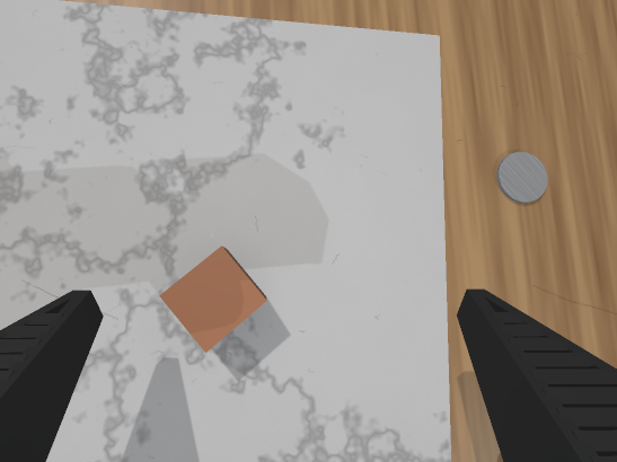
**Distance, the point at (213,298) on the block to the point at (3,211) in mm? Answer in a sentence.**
The direct distance between the point at (213,298) on the block and the point at (3,211) works out to 85 mm.

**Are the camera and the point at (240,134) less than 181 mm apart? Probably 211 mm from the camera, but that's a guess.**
yep

